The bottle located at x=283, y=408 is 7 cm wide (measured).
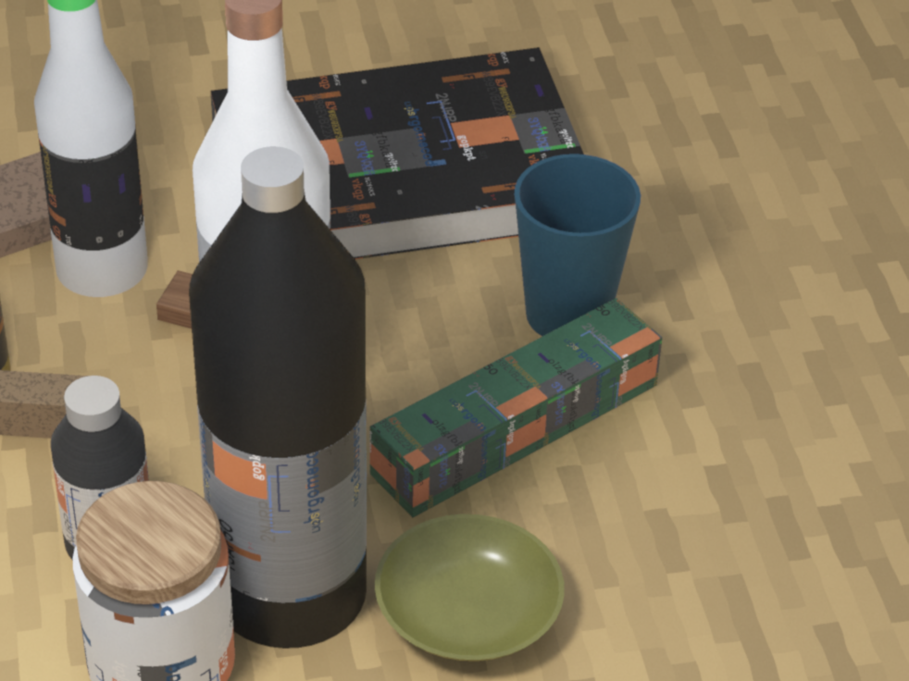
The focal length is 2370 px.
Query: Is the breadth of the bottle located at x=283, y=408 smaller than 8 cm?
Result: Yes.
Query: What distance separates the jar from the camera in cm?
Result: ~99 cm.
